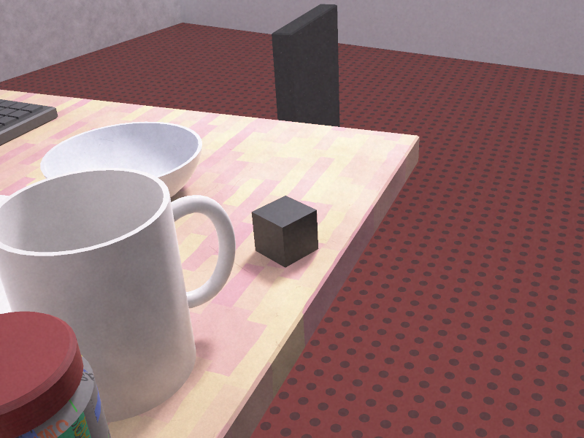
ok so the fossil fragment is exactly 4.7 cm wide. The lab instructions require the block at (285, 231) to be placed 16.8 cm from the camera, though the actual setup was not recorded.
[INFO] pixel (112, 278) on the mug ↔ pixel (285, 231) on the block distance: 16.1 cm.
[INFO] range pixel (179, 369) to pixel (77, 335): 6.5 cm.
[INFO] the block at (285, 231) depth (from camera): 44 cm.
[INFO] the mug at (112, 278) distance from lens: 30.1 cm.
